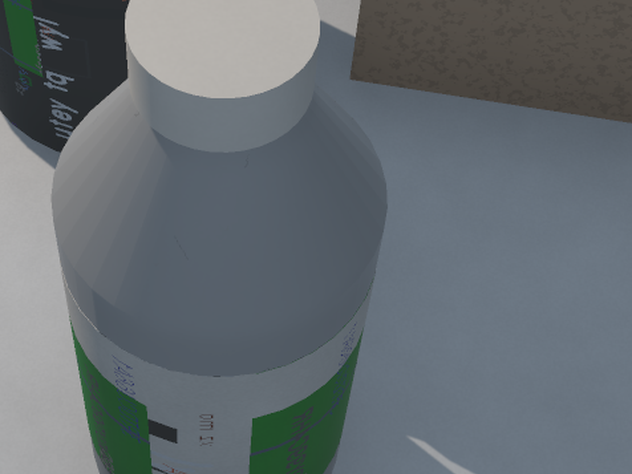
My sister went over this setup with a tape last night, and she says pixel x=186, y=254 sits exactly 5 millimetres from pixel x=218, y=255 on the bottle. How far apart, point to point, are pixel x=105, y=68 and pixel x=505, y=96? 115 millimetres.
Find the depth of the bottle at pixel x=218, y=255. 204 millimetres.
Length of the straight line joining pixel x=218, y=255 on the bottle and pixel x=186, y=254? 5 millimetres.
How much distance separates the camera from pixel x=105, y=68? 308 millimetres.
